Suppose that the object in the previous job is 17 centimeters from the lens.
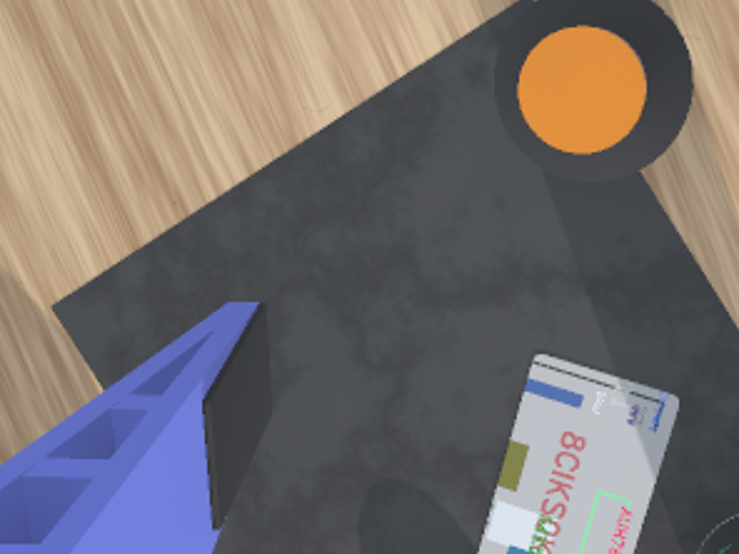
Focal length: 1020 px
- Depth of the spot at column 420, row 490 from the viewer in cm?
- 39 centimeters
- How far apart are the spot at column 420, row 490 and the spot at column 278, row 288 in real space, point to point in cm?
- 9 centimeters
